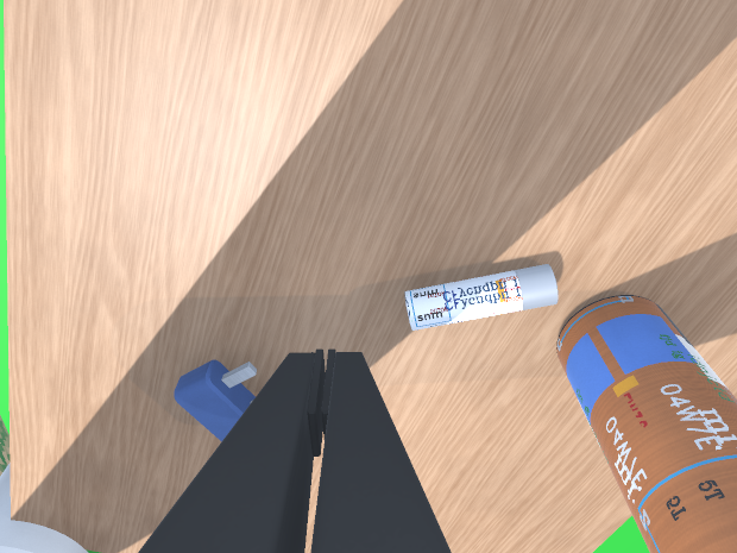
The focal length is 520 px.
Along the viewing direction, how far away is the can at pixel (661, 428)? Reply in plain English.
0.181 metres from the camera.
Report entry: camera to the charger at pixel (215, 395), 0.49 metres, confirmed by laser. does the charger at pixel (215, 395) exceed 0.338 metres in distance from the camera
Yep
